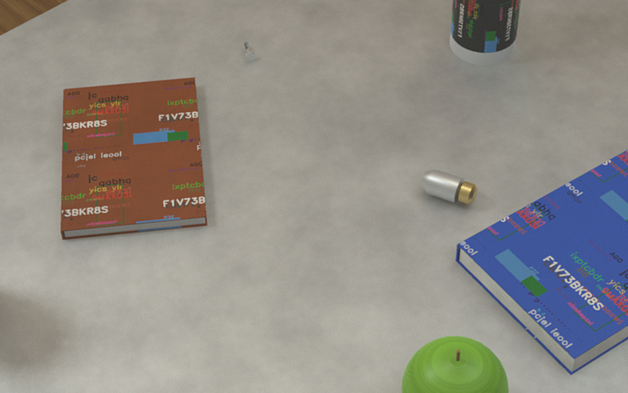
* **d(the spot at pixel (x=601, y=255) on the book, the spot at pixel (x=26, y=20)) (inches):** 61.9
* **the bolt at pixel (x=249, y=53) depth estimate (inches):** 49.1
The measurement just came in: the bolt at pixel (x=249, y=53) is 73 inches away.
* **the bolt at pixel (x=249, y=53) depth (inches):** 73
